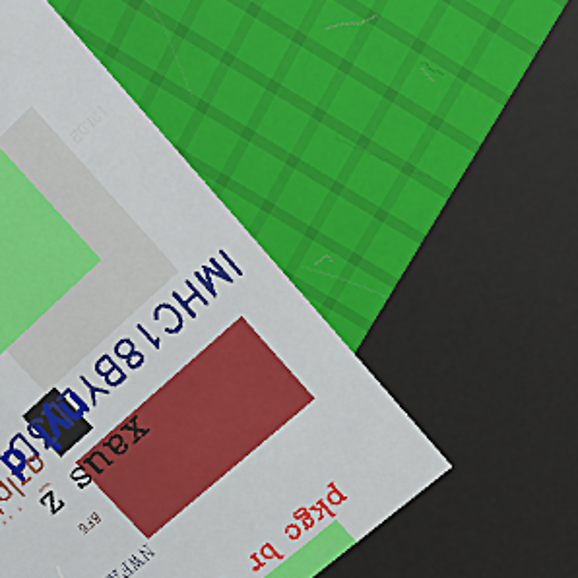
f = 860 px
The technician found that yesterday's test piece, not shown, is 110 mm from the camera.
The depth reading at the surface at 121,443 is 201 mm.
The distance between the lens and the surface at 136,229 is 195 mm.
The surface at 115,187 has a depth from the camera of 195 mm.
